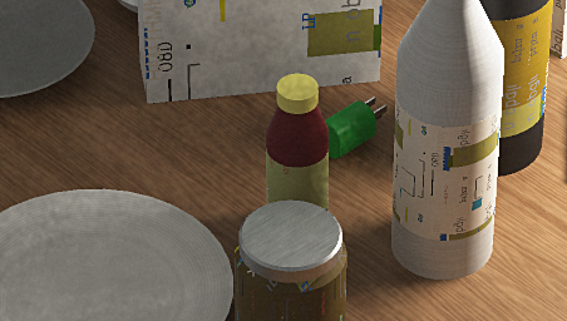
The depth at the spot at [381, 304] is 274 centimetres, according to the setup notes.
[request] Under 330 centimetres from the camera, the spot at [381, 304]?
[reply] yep
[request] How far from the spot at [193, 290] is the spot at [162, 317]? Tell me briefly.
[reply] 4 centimetres
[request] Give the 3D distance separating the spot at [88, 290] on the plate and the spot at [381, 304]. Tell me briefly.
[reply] It comes to 27 centimetres.
